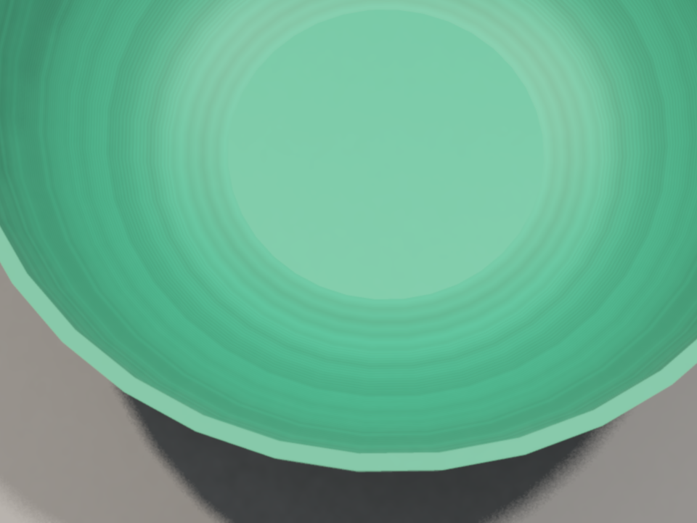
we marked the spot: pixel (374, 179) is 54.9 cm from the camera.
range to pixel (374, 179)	54.9 cm
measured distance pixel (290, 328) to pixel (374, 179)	5 cm
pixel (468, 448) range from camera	45 cm
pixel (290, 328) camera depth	53.1 cm
